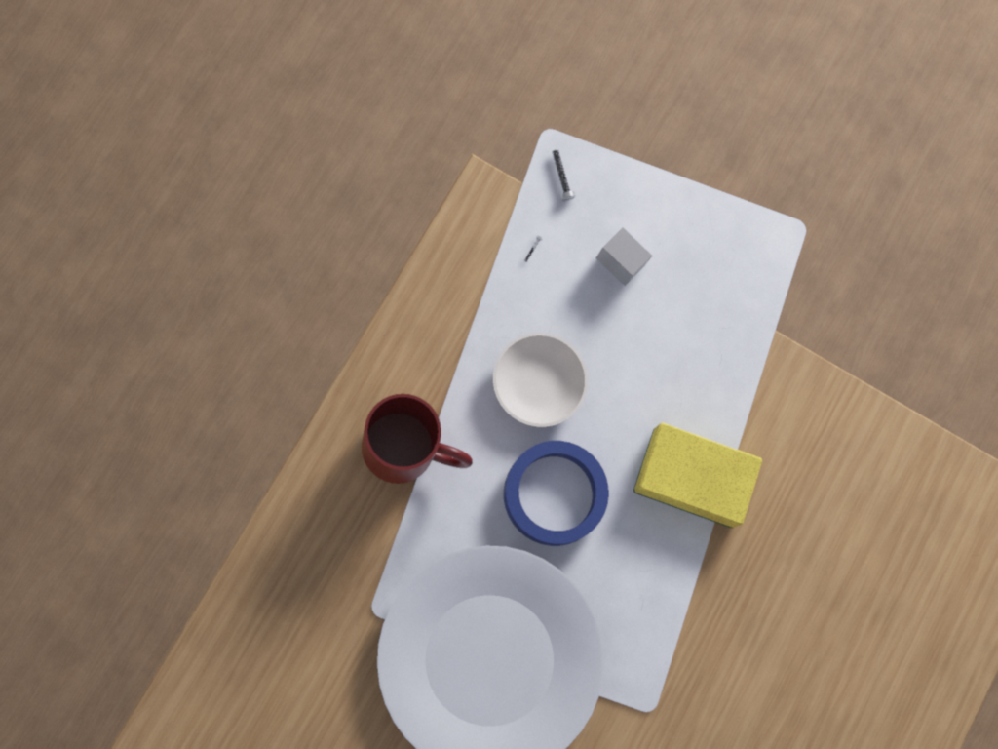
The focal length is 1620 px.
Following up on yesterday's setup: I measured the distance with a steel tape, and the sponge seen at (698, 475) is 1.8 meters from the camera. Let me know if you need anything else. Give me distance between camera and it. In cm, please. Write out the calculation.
Depth ≈ 180.0 cm (from the question)
There's nothing to calculate: the depth is 180.0 cm.
